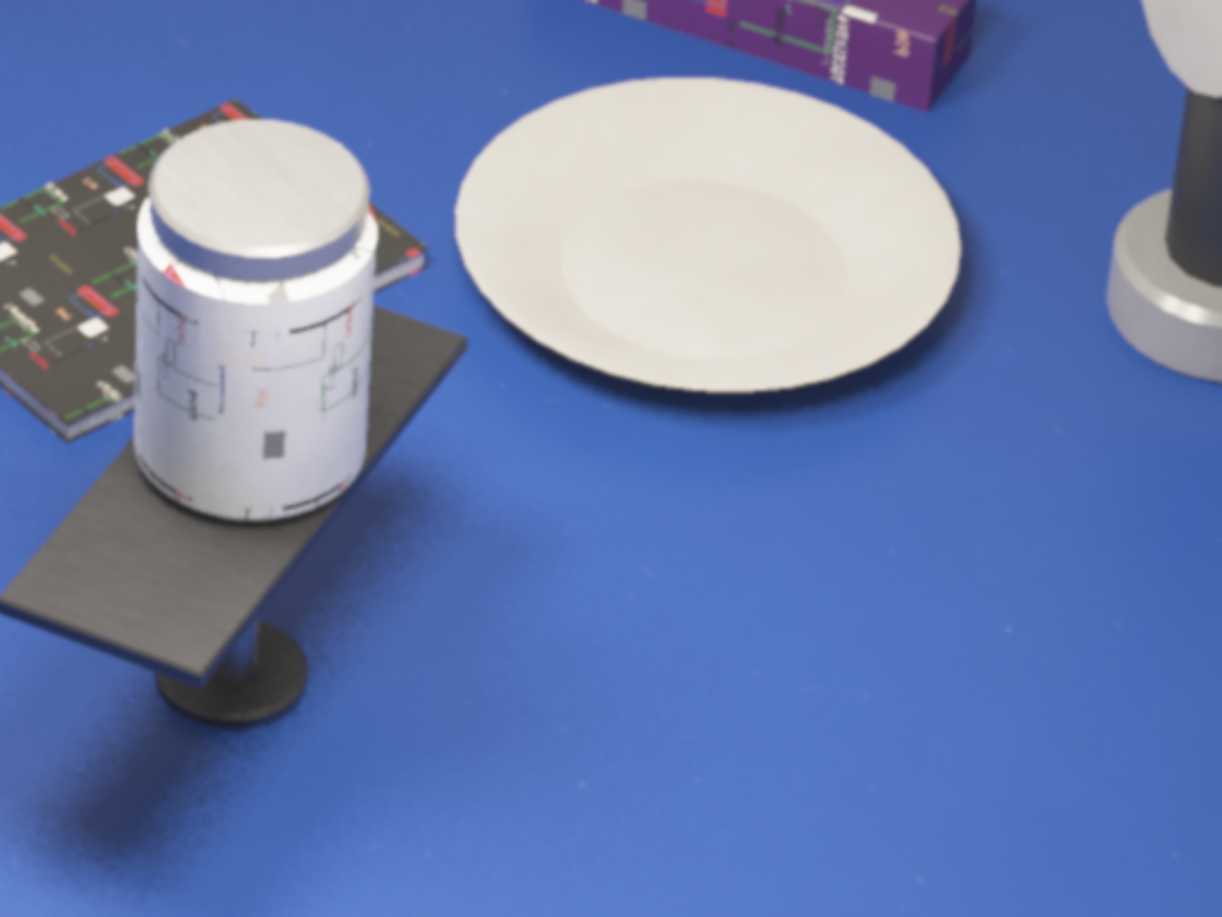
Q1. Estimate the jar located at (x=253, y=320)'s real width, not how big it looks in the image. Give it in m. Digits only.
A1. 0.08

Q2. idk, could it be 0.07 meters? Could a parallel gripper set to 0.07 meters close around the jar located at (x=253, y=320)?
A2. no

